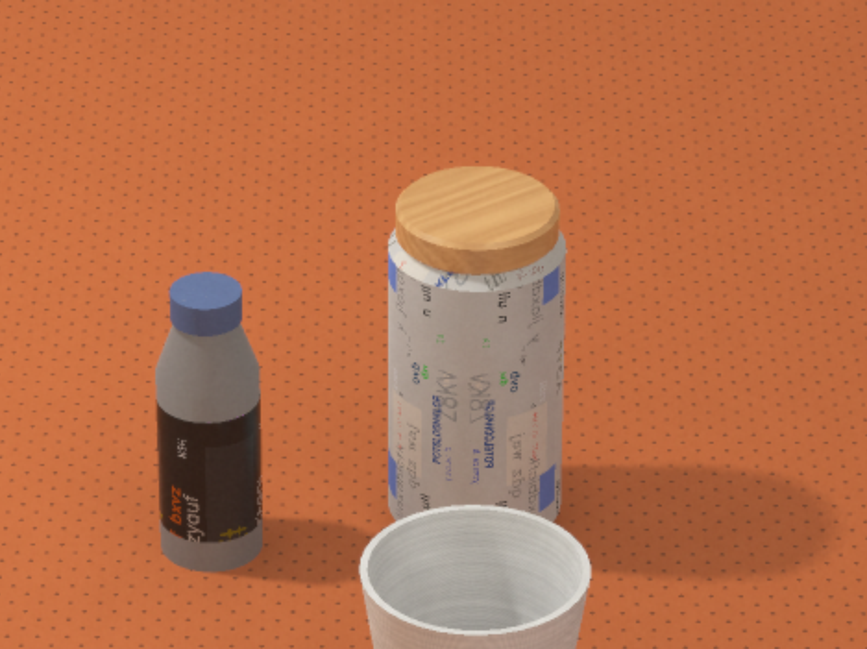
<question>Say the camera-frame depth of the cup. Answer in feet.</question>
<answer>6.2</answer>
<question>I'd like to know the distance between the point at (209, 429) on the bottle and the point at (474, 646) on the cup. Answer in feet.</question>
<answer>0.7</answer>
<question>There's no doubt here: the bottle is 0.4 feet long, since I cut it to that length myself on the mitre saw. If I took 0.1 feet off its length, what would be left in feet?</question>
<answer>0.3</answer>
